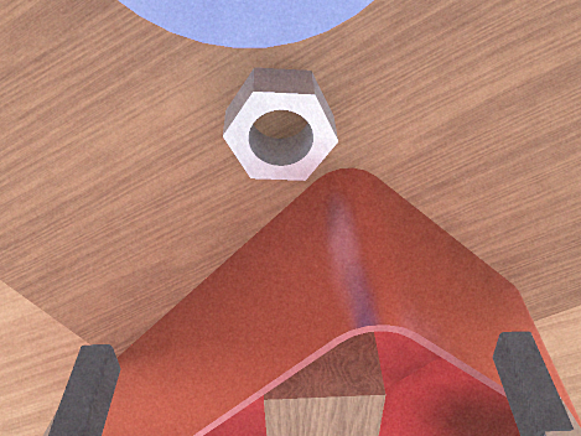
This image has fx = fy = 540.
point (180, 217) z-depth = 25.8 centimetres
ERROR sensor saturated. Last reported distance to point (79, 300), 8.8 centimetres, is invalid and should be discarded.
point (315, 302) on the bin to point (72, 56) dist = 13 centimetres
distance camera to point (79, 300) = 29.3 centimetres
